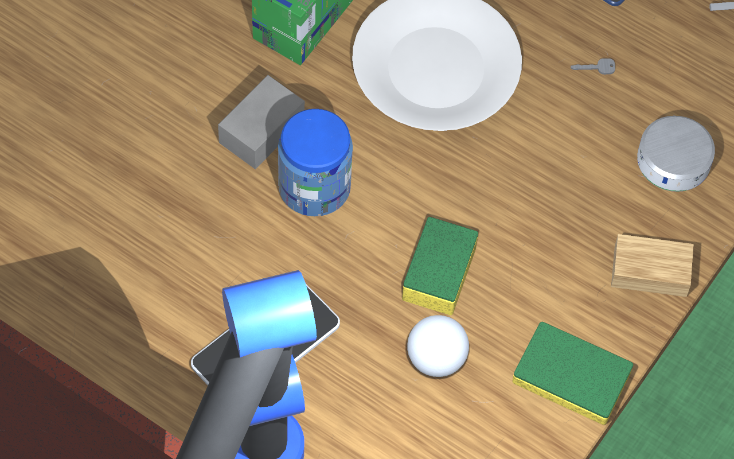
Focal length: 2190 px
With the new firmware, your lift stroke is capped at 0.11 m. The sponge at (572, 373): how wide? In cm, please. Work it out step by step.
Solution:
Distance from the camera ≈ 236.4 cm
Opposite edges: (558, 404), (586, 341)
Size in the image = √((586 − 558)² + (404 − 341)²) = 69 px
Real size = distance from the camera × size in the image / focal length = 236.4 × 69 / 2190 = 7.4 cm
